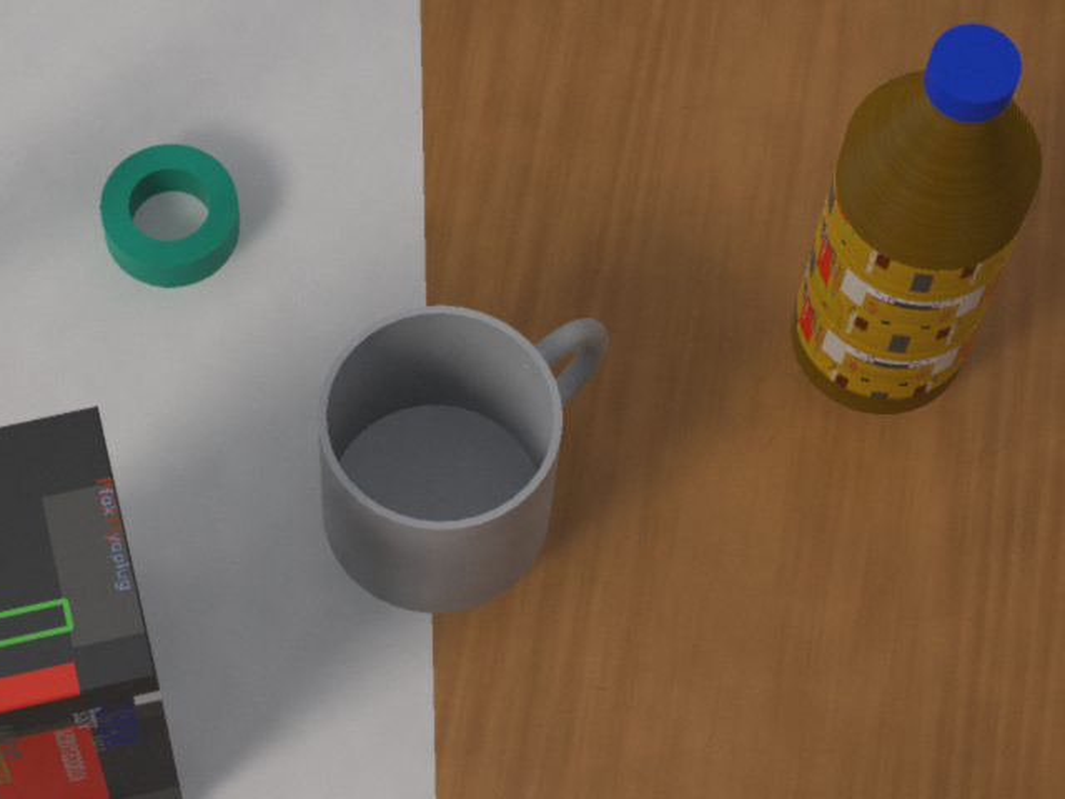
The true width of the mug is 9 cm.
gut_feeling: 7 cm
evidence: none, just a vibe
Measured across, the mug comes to 9 cm.
